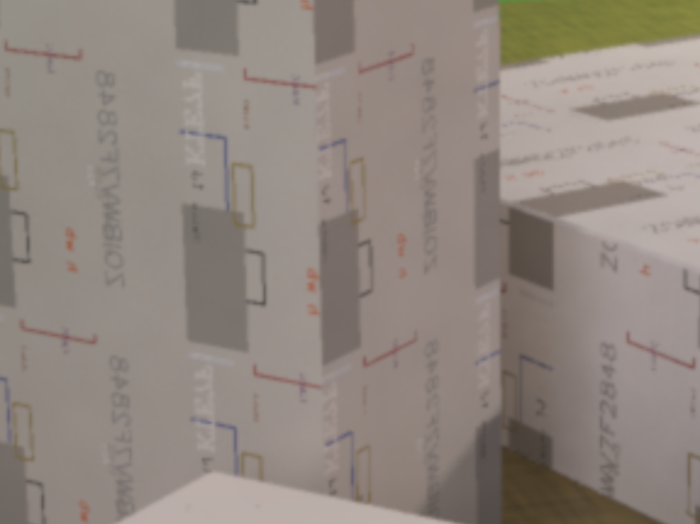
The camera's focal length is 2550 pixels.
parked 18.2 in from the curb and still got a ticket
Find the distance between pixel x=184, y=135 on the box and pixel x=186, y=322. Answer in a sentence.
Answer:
It's about 1.3 in.
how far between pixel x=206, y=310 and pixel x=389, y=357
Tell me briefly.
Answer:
Roughly 1.3 in in a straight line.
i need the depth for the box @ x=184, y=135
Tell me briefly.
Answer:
Around 17 in.
